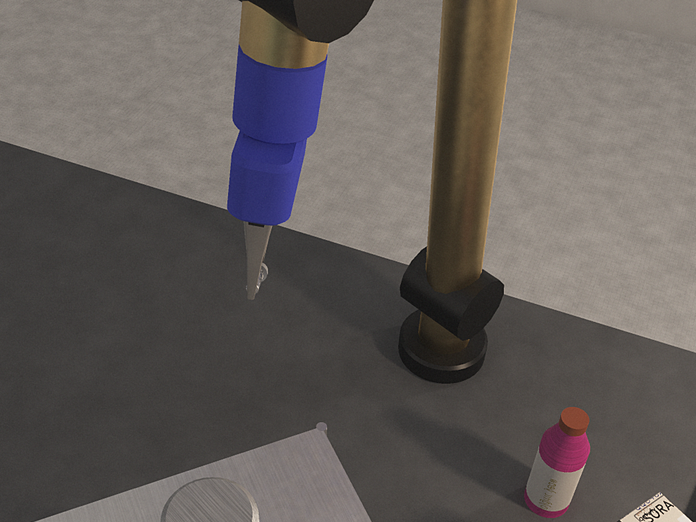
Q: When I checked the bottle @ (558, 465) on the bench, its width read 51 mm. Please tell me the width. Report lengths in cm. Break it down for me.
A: Real size ≈ 5.1 cm (given)
There's nothing to calculate: the width is 5.1 cm.
